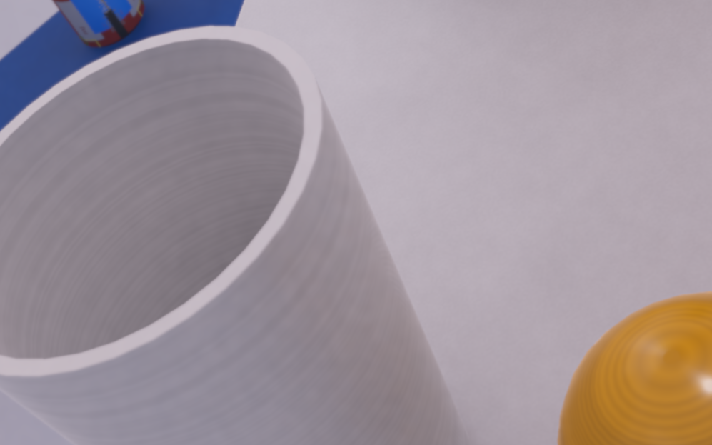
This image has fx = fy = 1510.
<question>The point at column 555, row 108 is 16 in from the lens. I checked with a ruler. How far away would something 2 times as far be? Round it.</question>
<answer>32 in</answer>
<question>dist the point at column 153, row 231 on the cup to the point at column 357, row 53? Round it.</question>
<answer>6 in</answer>
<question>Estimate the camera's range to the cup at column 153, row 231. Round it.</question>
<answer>13 in</answer>
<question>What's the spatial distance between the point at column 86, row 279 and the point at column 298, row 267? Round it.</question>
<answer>3 in</answer>
